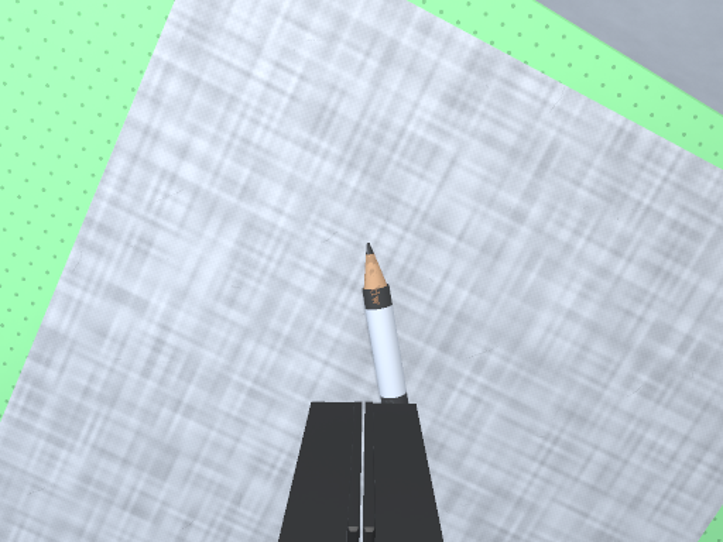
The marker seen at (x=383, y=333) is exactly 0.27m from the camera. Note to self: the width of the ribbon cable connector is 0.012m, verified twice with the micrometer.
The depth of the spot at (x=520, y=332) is 0.286m.
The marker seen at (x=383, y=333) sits 0.27m from the camera.
